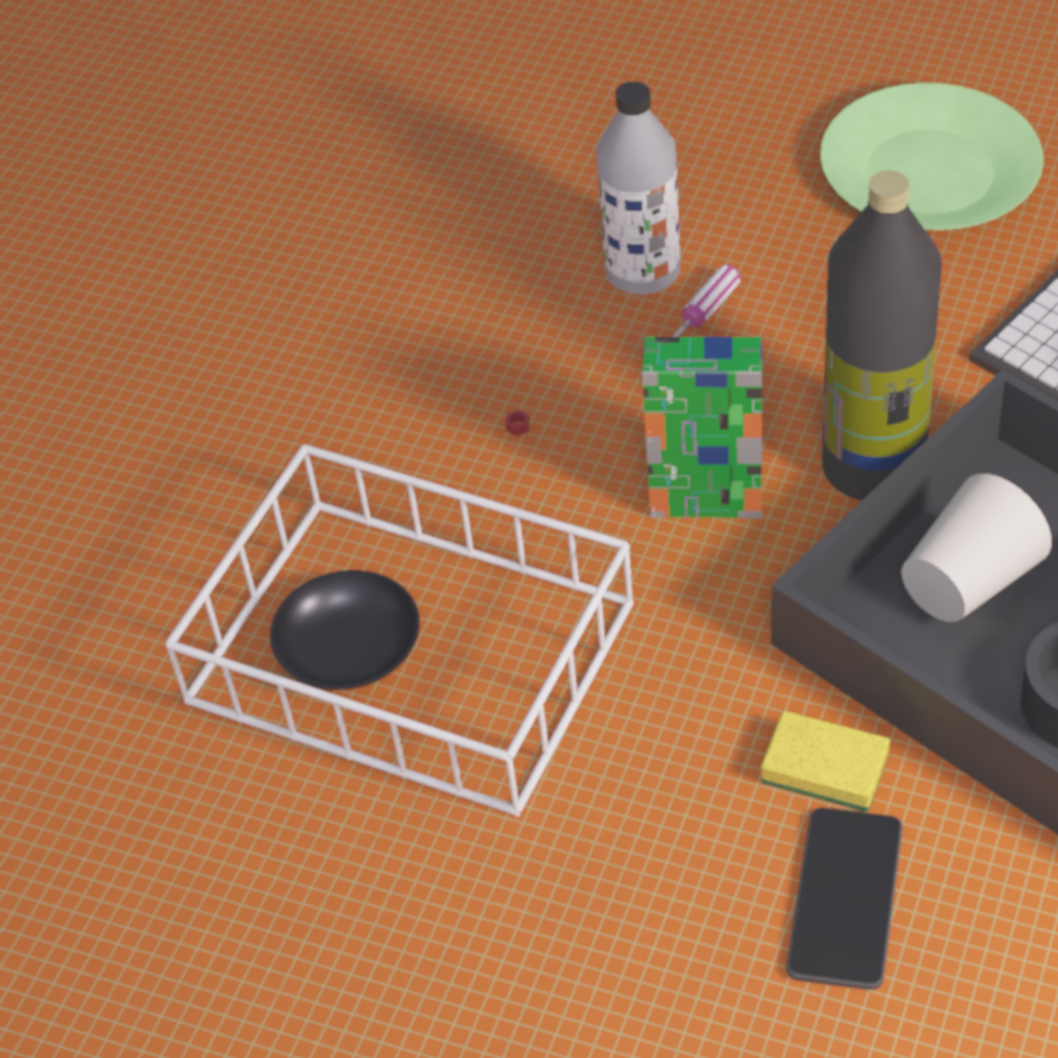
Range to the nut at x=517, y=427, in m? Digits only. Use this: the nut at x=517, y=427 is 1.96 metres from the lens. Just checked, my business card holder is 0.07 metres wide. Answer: 1.96
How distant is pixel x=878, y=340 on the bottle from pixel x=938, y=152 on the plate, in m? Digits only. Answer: 0.48
